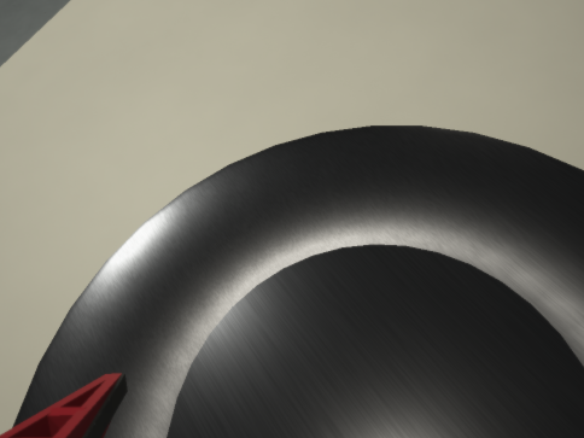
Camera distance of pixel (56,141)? Its depth is about 29 centimeters.
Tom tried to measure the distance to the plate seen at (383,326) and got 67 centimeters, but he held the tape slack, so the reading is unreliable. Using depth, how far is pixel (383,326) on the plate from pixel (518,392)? Roughly 5 centimeters.
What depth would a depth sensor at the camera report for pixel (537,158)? Roughly 20 centimeters.
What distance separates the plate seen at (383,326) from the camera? 19 centimeters from the camera.
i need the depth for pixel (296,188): It's 22 centimeters away.
